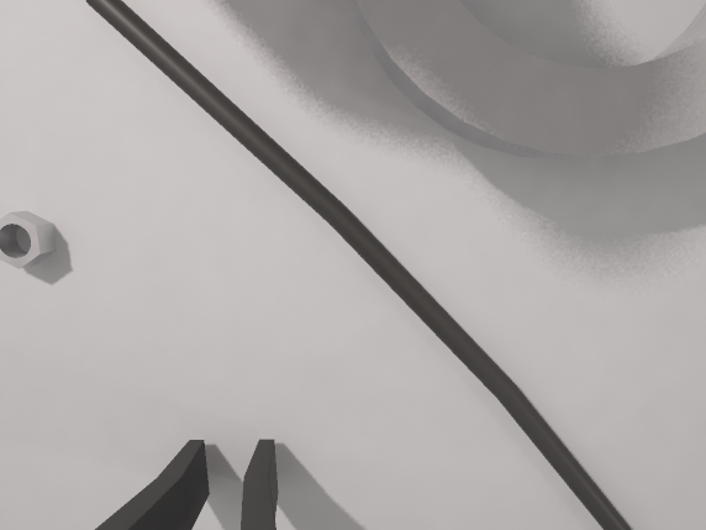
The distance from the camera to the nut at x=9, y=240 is 0.136 m.
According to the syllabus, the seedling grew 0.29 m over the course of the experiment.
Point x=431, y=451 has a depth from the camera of 0.142 m.
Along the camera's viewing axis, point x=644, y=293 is 0.131 m out.
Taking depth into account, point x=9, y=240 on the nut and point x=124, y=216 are 0.031 m apart.
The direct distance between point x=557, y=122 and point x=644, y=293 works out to 0.058 m.
